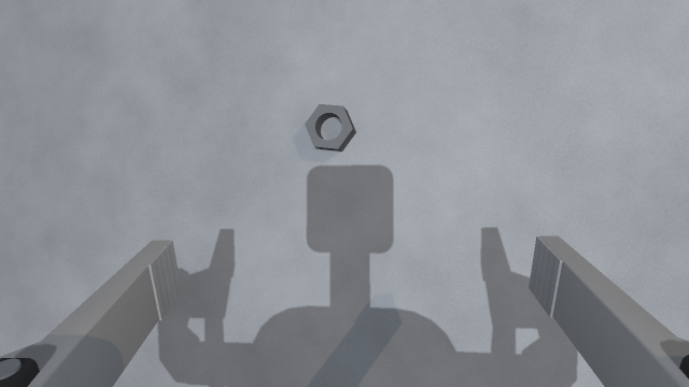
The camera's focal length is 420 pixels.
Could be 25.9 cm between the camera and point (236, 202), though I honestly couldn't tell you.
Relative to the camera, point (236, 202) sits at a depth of 20.4 cm.
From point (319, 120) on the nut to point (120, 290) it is 11.6 cm.
